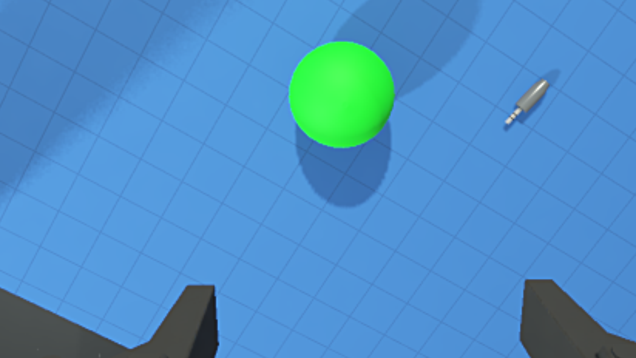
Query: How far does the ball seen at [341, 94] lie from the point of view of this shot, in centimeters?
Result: Roughly 30.8 centimetres
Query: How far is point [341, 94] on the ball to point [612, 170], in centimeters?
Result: Roughly 22.5 centimetres
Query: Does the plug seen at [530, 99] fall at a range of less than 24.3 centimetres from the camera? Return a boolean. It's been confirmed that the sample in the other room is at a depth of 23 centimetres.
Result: False
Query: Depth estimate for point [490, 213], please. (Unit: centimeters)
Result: Roughly 40.5 centimetres
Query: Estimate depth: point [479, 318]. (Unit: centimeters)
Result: Roughly 43.3 centimetres
